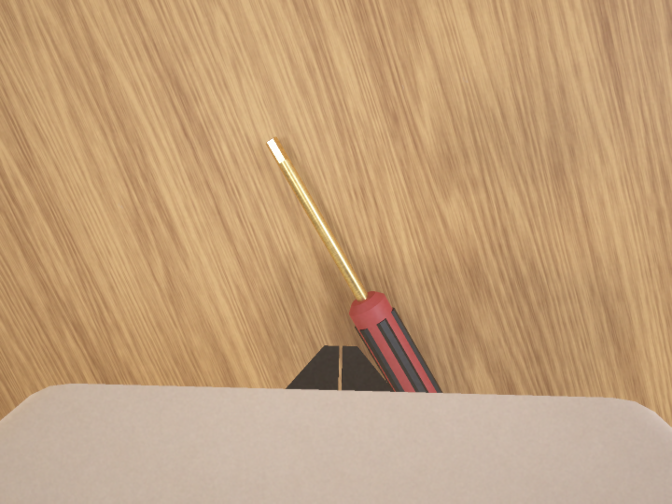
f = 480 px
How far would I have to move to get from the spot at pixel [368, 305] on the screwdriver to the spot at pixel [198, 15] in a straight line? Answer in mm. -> 138 millimetres
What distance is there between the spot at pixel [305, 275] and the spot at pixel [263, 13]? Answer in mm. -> 111 millimetres
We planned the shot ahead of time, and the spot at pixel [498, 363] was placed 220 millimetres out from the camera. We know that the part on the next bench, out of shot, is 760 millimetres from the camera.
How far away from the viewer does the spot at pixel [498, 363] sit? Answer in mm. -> 220 millimetres
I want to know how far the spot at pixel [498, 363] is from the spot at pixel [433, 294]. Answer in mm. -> 45 millimetres
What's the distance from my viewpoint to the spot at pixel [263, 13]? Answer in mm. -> 192 millimetres
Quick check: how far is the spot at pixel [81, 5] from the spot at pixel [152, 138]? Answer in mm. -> 59 millimetres
